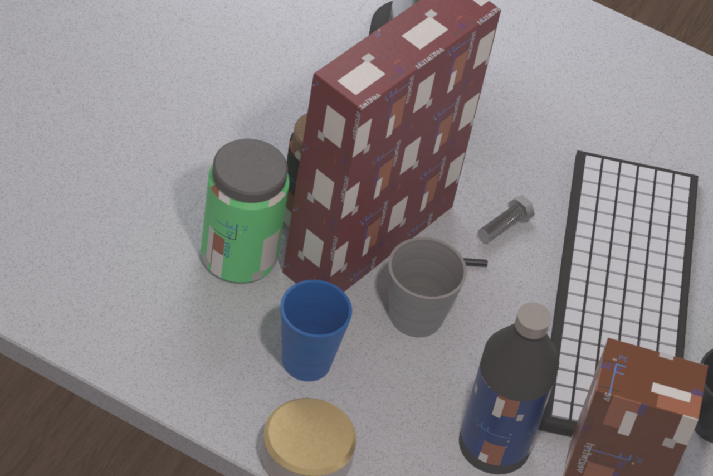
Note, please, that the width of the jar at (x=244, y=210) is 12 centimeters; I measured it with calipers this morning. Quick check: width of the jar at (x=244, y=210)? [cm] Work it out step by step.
Actual size = 12.0 cm, as given
So the width is 12.0 cm.
